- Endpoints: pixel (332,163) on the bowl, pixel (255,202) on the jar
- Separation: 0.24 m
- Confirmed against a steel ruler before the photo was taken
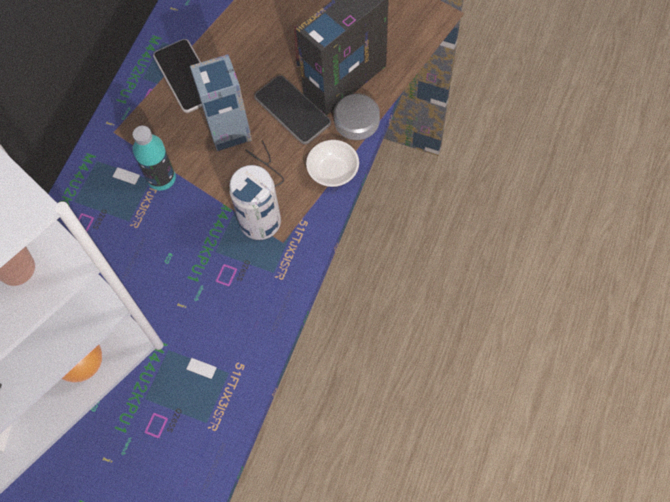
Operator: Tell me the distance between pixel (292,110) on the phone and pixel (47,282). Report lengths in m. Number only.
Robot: 0.67
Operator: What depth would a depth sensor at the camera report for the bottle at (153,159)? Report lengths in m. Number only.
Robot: 1.57
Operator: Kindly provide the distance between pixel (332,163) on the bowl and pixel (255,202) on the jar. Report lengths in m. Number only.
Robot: 0.24
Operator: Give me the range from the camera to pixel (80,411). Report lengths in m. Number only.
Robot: 1.5
